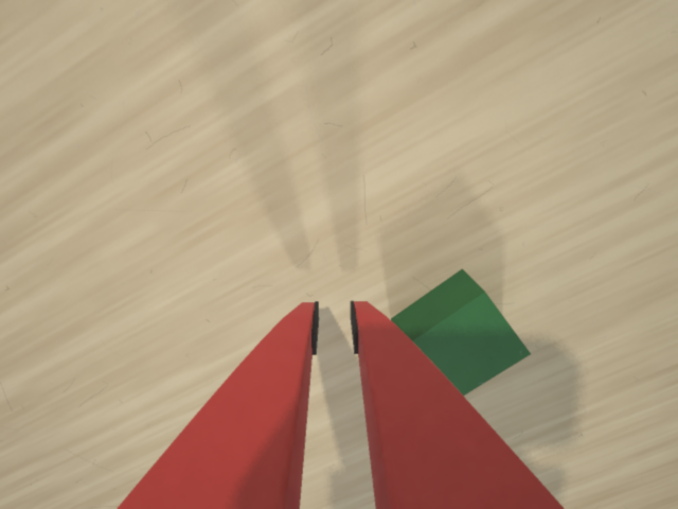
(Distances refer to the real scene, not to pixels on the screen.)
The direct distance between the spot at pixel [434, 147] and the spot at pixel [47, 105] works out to 5.5 inches.
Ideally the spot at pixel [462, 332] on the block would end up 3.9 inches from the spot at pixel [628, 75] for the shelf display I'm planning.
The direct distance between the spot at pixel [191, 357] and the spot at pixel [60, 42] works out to 5 inches.
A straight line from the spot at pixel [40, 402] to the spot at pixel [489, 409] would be 8.2 inches long.
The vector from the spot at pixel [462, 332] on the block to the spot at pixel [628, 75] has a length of 4.2 inches.
